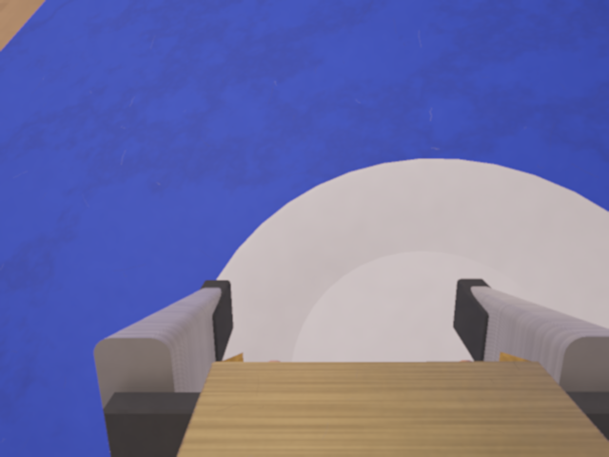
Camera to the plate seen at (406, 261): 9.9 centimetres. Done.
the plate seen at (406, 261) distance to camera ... 9.9 centimetres
